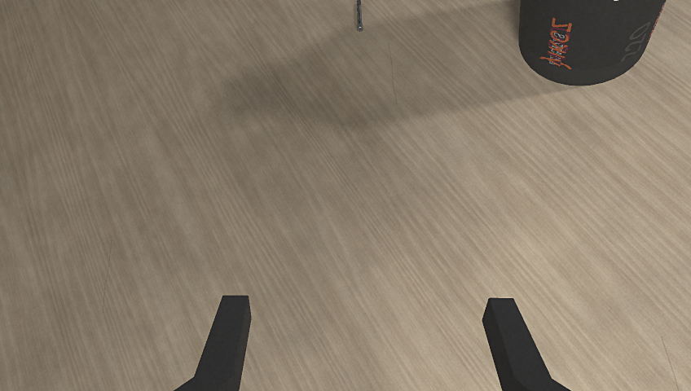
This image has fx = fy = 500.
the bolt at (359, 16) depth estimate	33 cm
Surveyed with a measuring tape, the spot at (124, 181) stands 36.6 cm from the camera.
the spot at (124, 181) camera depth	36.6 cm
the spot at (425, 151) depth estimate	30.8 cm
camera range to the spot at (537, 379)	11.6 cm
